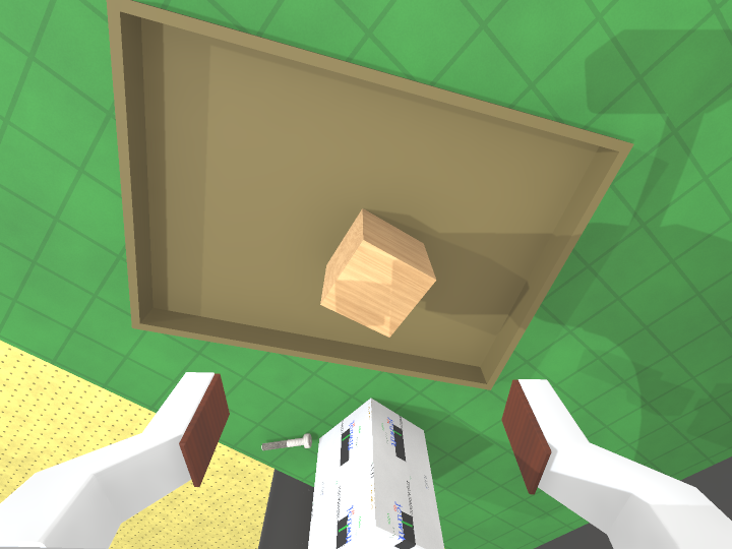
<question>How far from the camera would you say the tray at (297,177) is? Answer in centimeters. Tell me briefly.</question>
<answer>I'd say 20.7 cm.</answer>
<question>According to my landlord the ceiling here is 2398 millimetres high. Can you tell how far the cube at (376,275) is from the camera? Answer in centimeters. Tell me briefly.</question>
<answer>Its depth is about 18.8 cm.</answer>
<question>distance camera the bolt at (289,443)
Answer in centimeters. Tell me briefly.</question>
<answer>The depth is 31.5 cm.</answer>
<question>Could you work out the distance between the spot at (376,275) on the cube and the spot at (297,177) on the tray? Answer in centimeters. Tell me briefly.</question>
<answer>Close to 7.2 cm.</answer>
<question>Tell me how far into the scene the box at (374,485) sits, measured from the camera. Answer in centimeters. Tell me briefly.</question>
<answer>It's about 23.7 cm away.</answer>
